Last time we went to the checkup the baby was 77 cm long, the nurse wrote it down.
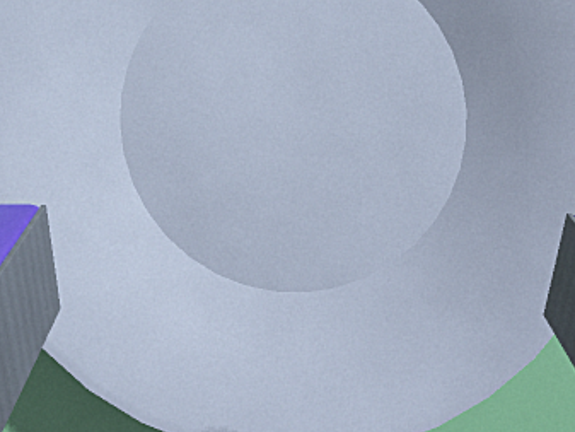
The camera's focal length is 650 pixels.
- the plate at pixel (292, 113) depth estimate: 18 cm.
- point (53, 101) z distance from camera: 17 cm.
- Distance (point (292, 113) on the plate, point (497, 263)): 7 cm.
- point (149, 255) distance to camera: 18 cm.
